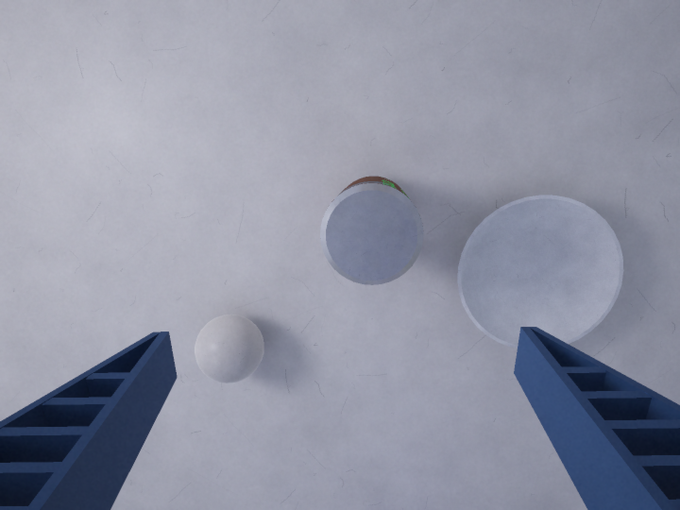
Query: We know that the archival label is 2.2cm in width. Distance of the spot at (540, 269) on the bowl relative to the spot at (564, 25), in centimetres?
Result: They're about 20cm apart.
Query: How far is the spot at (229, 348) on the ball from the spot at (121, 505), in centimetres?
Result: Roughly 26.6cm.
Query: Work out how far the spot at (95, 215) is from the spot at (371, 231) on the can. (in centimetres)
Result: Roughly 28.7cm in a straight line.
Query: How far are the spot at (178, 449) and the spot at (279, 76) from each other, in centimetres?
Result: Estimated: 38.2cm.
